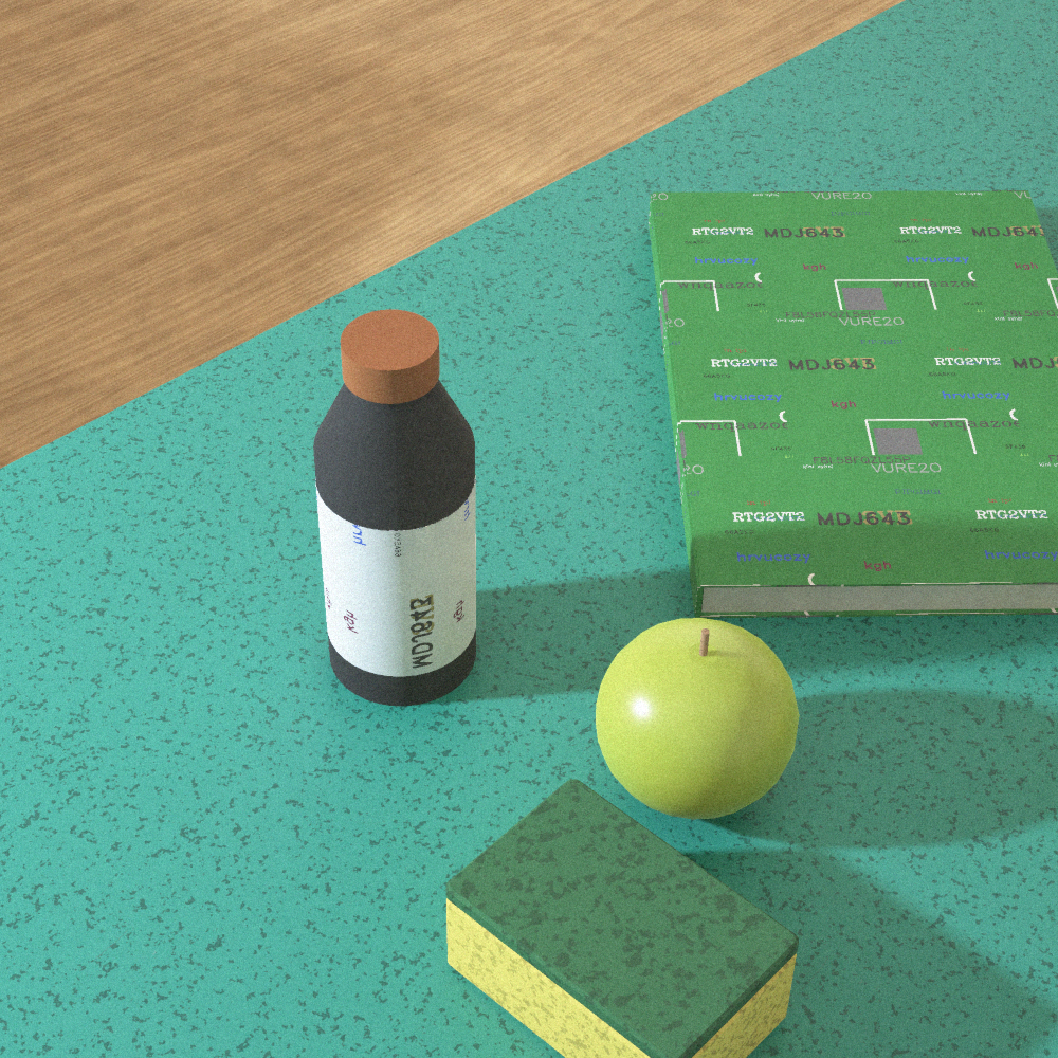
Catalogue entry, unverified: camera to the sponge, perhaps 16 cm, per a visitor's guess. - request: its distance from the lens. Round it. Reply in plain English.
About 59 cm.

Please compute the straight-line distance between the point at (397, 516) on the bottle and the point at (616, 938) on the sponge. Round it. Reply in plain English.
15 cm or so.

